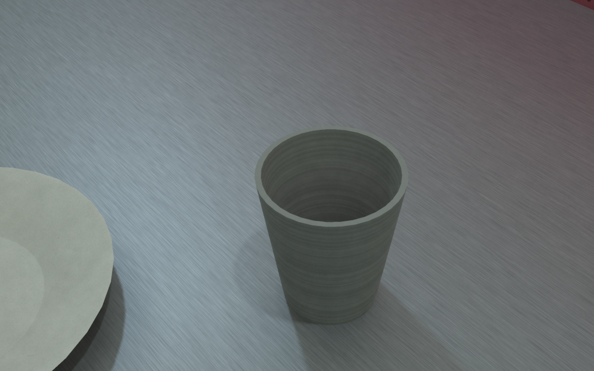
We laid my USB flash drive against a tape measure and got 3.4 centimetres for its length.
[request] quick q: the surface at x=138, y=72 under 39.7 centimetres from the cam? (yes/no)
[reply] No
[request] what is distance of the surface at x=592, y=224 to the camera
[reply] Approximately 45.1 centimetres
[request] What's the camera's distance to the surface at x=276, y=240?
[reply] Approximately 36.5 centimetres
